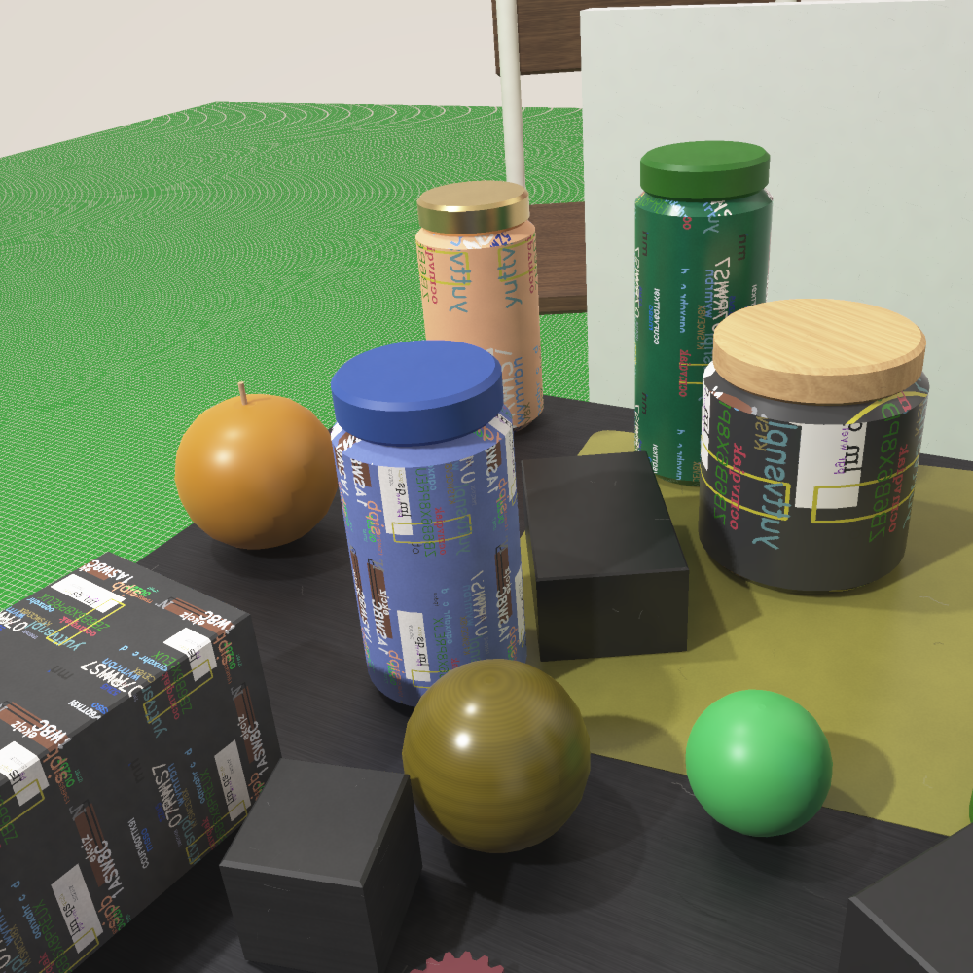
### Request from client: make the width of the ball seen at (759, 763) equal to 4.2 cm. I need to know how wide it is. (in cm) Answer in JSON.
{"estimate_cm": 4.1}

